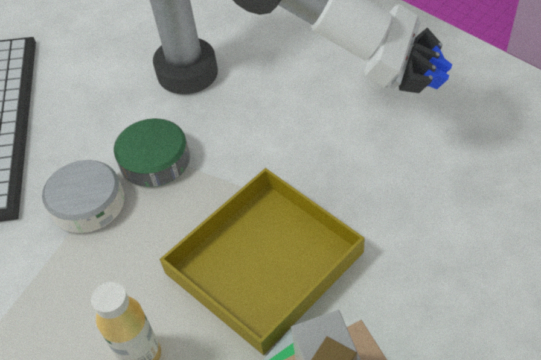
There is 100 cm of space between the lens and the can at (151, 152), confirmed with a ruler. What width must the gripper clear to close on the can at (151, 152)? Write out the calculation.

Distance ≈ 100.0 cm (given)
Edges: (117, 162), (186, 143)
Span in pixels = √((186 − 117)² + (162 − 143)²) = 72 px
Focal length ≈ 730 px
Physical span = distance × span in pixels ÷ focal length = 100.0 × 72 ÷ 730 = 9.9 cm
